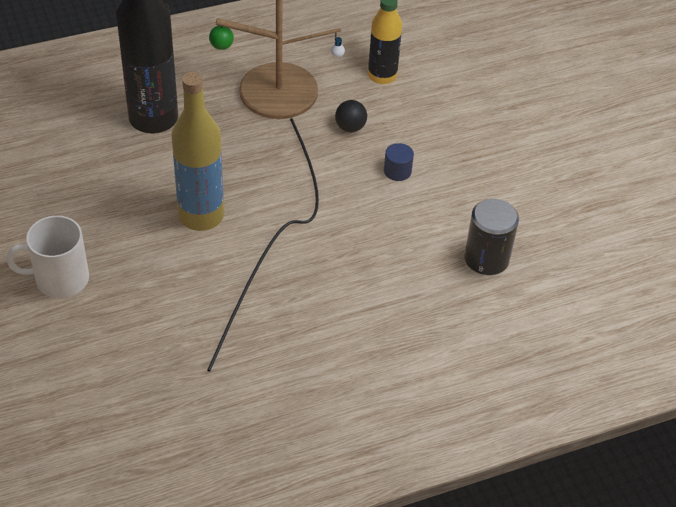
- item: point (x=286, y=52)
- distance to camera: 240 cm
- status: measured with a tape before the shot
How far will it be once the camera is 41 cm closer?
It works out to 199 cm.

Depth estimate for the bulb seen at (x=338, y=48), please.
The camera is 224 cm from the bulb seen at (x=338, y=48).

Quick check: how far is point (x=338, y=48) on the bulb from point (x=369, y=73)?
13 cm

